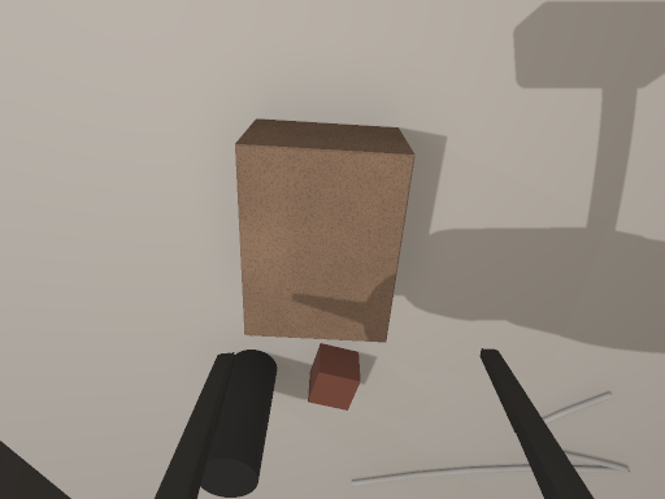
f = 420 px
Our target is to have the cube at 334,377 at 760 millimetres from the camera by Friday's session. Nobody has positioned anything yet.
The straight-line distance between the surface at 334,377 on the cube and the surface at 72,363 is 194 millimetres.
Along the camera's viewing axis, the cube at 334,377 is 273 millimetres out.
